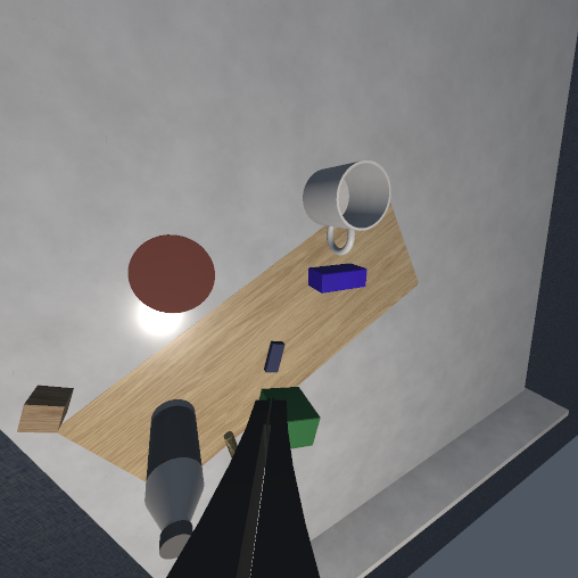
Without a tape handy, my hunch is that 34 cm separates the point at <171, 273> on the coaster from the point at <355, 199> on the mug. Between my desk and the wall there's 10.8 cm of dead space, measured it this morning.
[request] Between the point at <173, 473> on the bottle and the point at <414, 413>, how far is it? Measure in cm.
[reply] 57.1 cm
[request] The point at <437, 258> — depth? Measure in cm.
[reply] 52.9 cm
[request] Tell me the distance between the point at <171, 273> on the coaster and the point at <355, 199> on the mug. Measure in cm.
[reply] 27.5 cm
